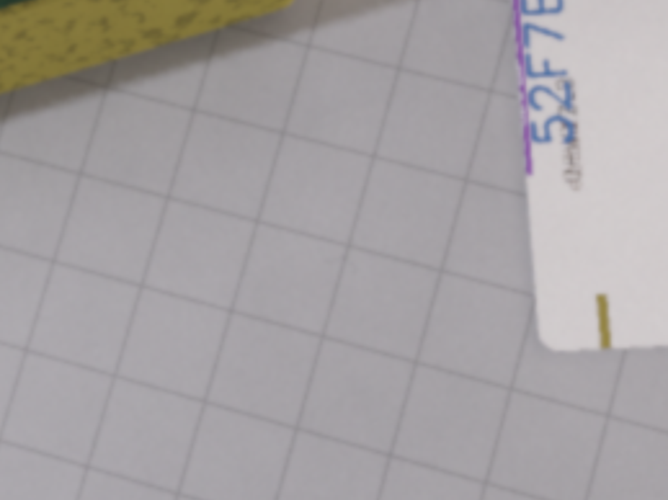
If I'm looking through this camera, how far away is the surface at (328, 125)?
About 8.3 inches.
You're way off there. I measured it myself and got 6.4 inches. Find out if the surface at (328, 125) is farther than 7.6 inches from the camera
No.
